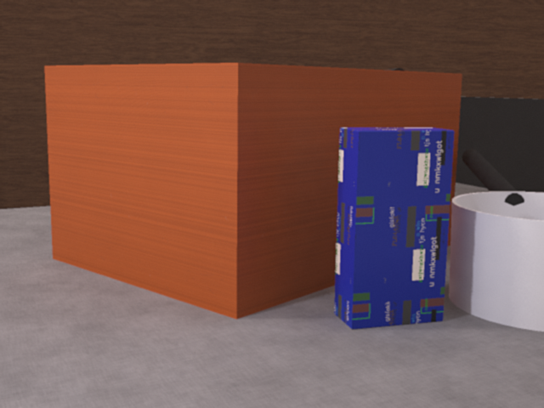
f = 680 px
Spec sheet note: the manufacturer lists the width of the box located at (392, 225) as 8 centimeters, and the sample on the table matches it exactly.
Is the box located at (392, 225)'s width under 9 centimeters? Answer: yep
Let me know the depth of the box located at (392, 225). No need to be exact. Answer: The camera is 48 centimeters from the box located at (392, 225).
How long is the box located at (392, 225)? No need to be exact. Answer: 14 centimeters.
